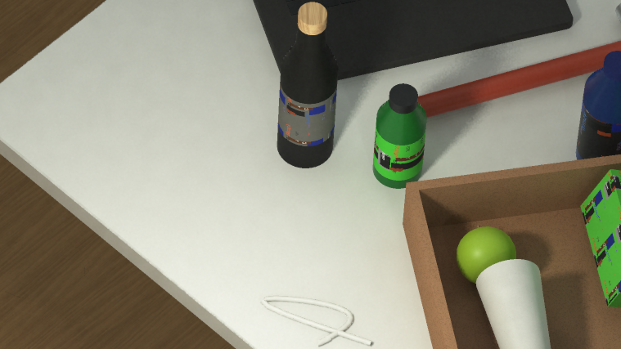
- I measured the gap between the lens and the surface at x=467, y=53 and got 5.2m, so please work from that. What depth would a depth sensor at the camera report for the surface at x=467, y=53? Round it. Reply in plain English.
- The range from the camera to the surface at x=467, y=53 is 5.2m.
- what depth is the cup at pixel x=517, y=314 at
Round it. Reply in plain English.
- The range from the camera to the cup at pixel x=517, y=314 is 4.9m.
